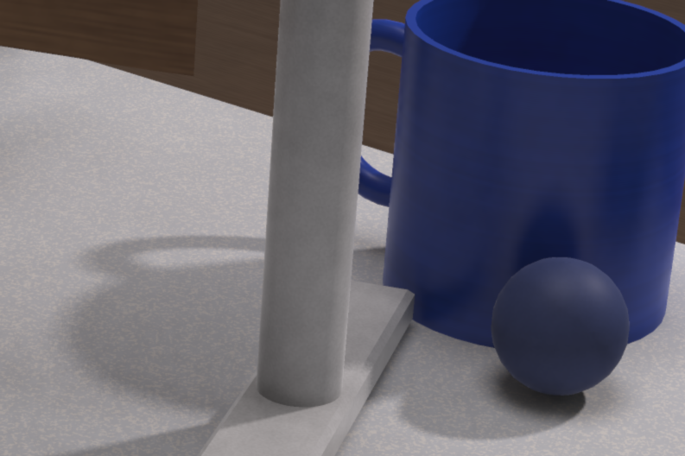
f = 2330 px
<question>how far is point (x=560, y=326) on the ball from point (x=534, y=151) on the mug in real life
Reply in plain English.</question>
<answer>Close to 56mm.</answer>
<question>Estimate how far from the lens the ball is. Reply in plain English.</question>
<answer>Depth: 651mm.</answer>
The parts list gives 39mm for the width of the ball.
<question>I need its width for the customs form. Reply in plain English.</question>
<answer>I'll go with the given 39mm.</answer>
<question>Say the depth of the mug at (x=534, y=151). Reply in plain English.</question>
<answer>677mm from the camera.</answer>
